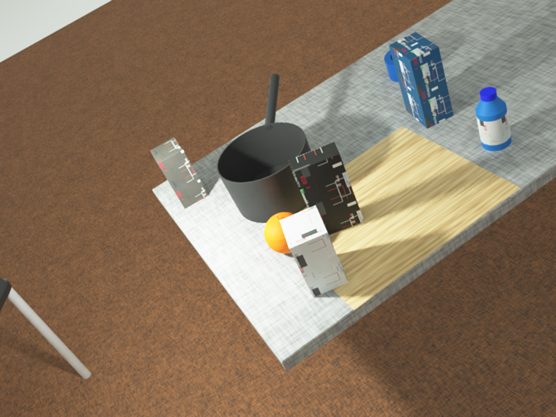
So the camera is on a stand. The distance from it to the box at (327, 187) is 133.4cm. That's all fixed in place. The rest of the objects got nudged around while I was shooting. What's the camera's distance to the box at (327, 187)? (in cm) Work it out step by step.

Depth: about 133.4 cm (your figure)
So the depth is 133.4 cm.
